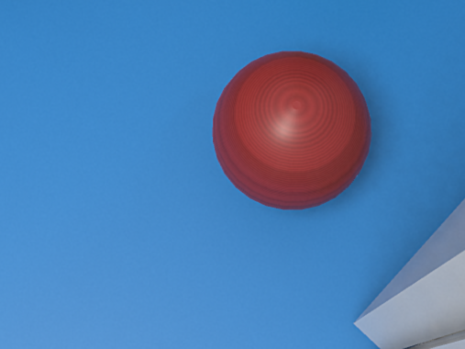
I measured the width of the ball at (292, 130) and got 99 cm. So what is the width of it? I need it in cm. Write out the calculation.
99 cm can't be right, so I'll go by the picture.
Distance ≈ 27.5 cm
Edges: (213, 130), (370, 130)
Apparent size = 370 − 213 = 157 px
Focal length ≈ 890 px
True size = distance × apparent size ÷ focal length = 27.5 × 157 ÷ 890 = 4.9 cm
